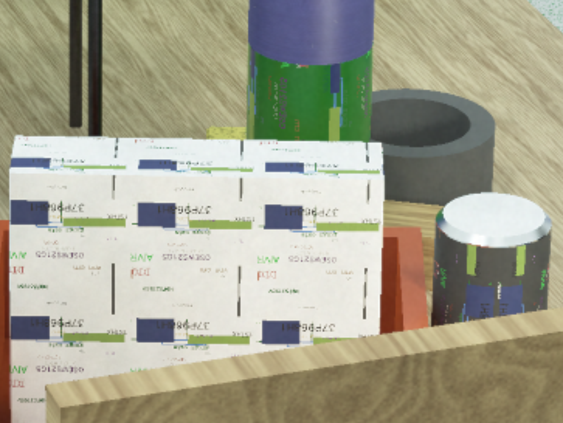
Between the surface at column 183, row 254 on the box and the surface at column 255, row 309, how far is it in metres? 0.05
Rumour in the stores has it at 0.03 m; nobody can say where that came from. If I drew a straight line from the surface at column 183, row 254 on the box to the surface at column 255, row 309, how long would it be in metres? 0.05
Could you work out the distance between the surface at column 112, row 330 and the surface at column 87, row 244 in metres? 0.05
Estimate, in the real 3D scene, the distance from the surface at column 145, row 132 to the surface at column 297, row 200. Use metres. 0.47
